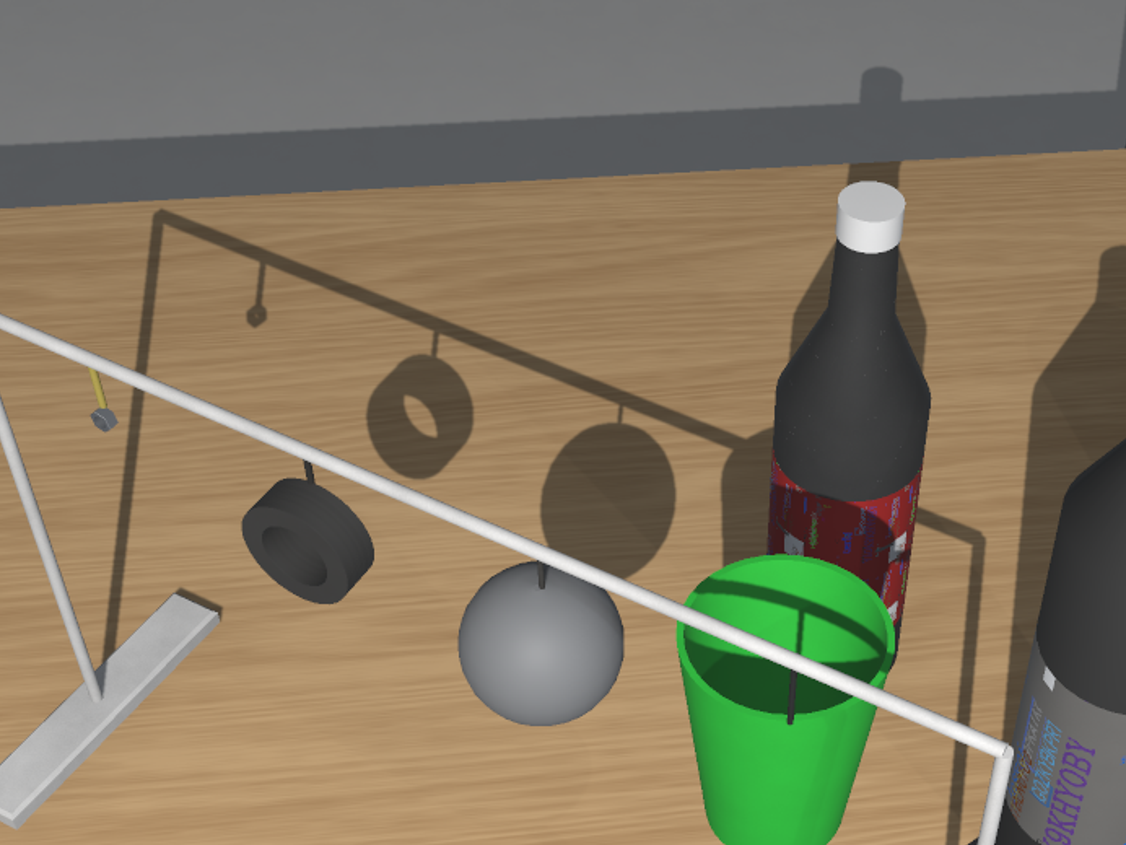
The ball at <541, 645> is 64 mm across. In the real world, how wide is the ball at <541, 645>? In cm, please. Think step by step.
True span = 6.4 cm, as given
There's nothing to calculate: the width is 6.4 cm.
